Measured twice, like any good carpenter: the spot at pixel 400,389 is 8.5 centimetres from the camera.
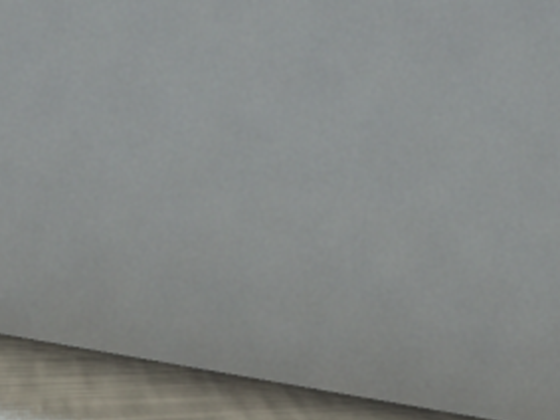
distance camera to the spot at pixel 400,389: 8.5 centimetres
